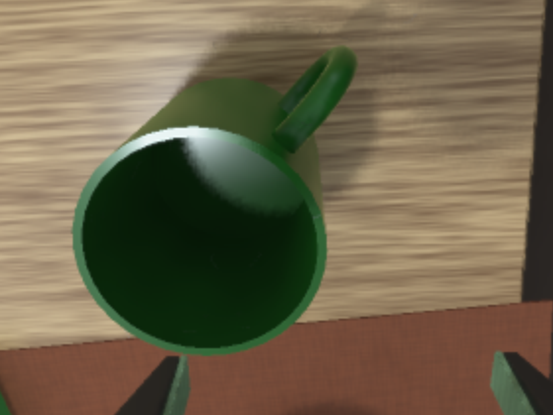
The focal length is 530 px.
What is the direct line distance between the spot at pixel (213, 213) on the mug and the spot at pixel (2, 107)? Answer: 108 mm
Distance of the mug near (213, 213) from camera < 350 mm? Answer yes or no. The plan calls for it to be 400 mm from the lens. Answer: Yes
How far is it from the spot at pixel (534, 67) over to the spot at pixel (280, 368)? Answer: 199 mm
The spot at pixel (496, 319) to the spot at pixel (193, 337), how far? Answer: 169 mm
